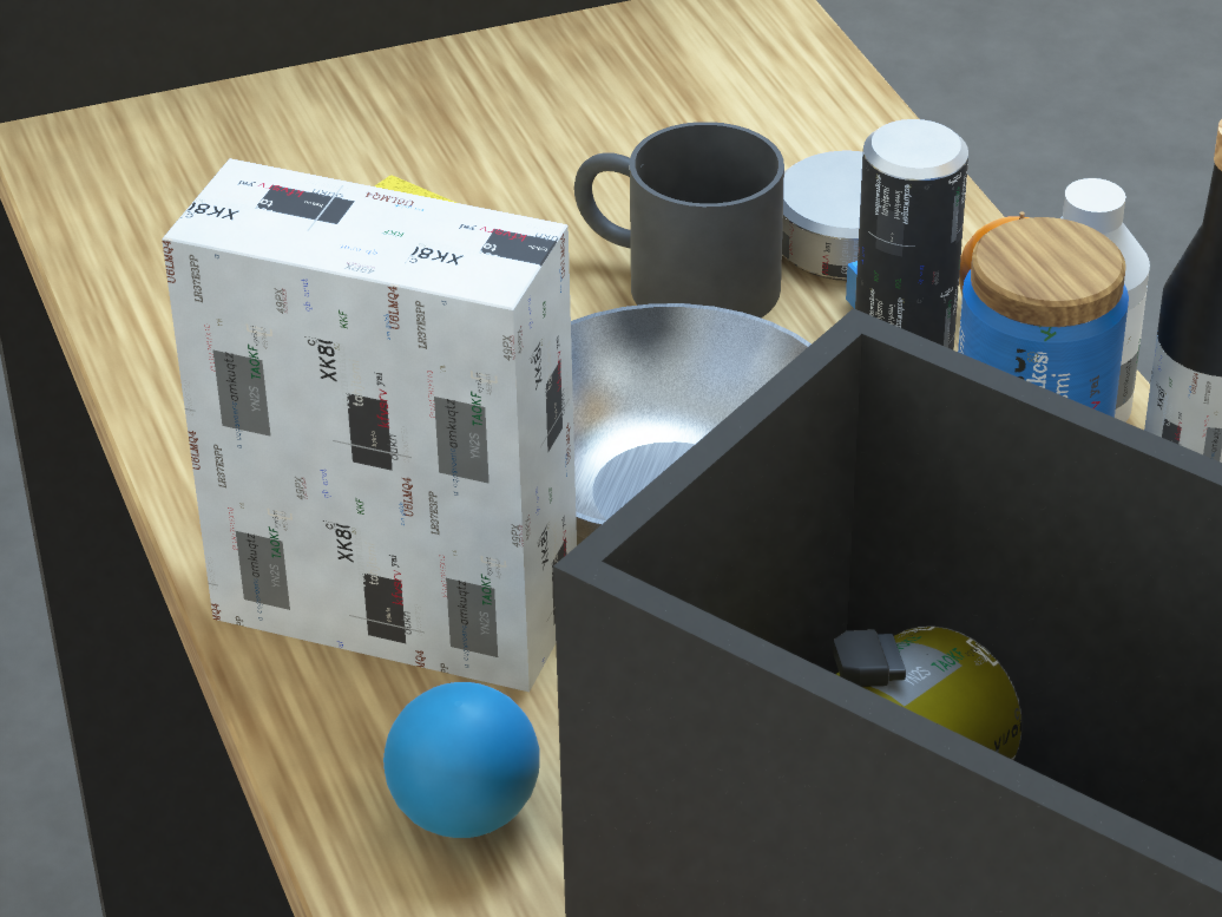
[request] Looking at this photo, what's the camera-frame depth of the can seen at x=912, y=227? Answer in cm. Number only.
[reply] 145
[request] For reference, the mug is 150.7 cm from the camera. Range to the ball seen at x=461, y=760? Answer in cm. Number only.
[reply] 121
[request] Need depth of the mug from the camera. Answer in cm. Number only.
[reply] 150.7
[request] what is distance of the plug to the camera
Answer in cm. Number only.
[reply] 113.9
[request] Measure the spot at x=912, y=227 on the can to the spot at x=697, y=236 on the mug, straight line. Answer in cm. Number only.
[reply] 12.4
